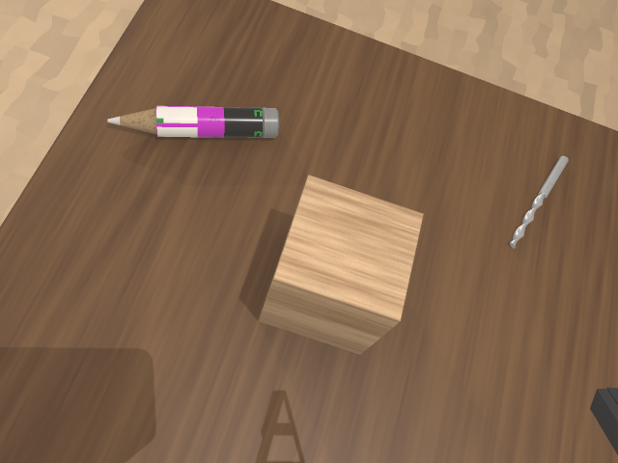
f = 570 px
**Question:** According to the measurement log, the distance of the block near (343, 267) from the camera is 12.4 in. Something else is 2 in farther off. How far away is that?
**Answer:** 14.4 in

